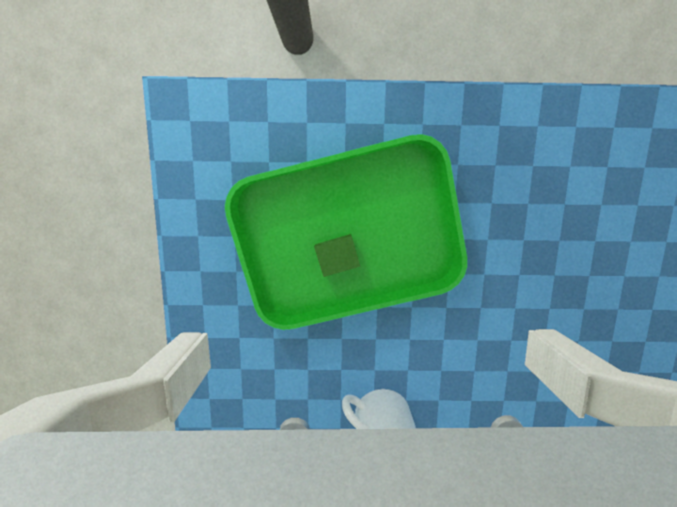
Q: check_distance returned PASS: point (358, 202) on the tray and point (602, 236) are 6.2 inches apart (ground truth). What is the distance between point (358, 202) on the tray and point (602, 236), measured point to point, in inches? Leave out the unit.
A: 6.2
